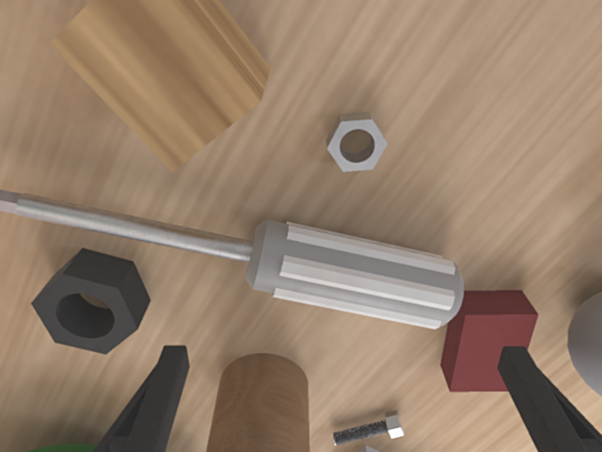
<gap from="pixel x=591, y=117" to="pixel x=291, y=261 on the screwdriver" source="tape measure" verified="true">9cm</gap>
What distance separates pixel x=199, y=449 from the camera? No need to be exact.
19cm.

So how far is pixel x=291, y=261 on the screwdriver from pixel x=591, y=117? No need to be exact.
9cm.

